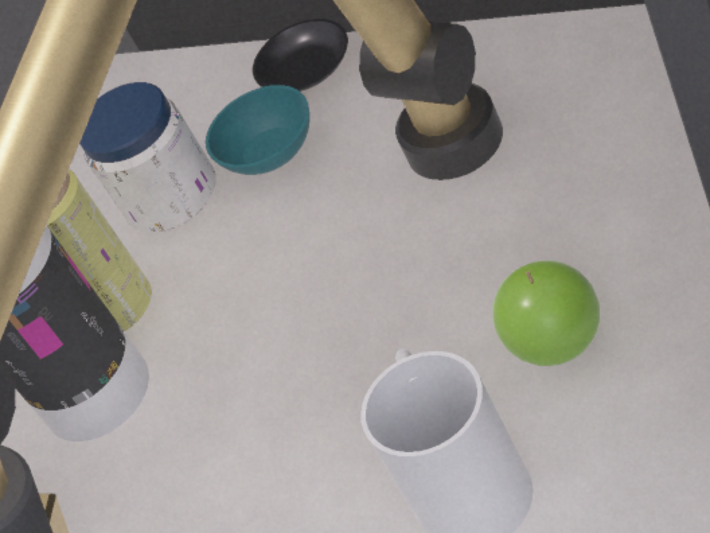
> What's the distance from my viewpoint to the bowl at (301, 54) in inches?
56.2
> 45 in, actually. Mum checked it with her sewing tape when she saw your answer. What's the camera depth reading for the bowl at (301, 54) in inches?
45
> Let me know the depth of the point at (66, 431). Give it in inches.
38.6
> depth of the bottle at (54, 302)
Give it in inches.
36
